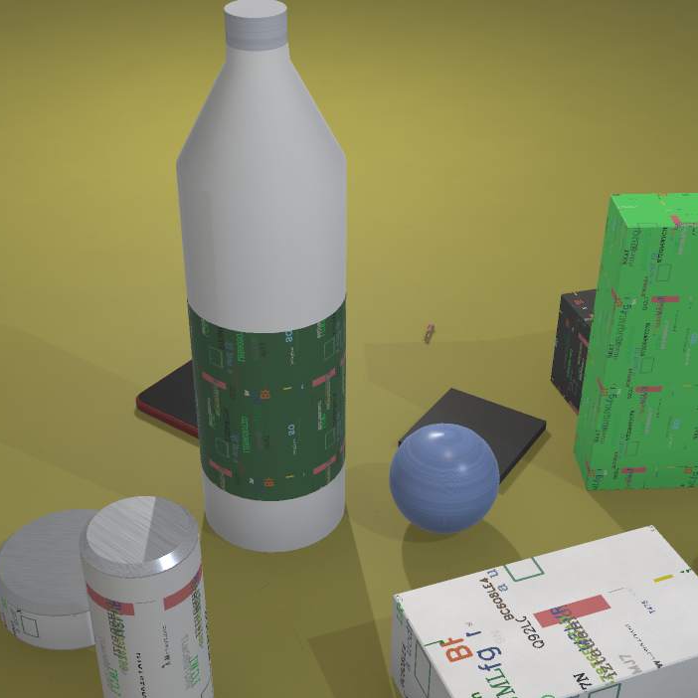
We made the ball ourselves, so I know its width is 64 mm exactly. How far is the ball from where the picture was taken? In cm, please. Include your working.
True size = 6.4 cm (your figure)
Edge pixels: (390, 478), (499, 478)
Apparent size = 499 - 390 = 109 px
Focal length ≈ 1190 px
Distance from the camera = focal length · true size / apparent size = 1190 · 6.4 / 109 = 69.9 cm
